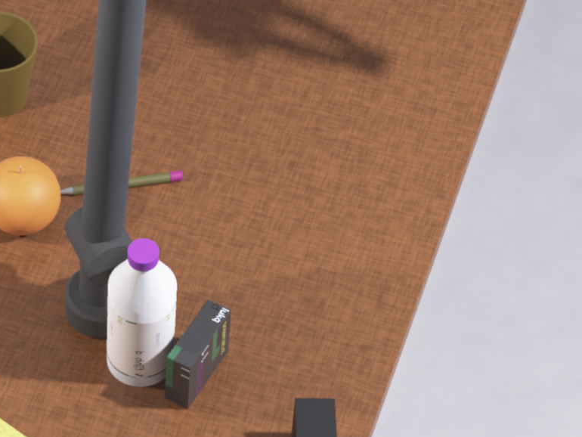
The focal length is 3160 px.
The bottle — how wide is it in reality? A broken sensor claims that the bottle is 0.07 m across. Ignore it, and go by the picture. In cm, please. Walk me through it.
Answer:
Depth: about 308.2 cm
Edges: (107, 311), (174, 313)
Size in pixels = sqrt((174 - 107)^2 + (313 - 311)^2) = 67 px
Real size = depth * size in pixels / focal length = 308.2 * 67 / 3160 = 6.5 cm
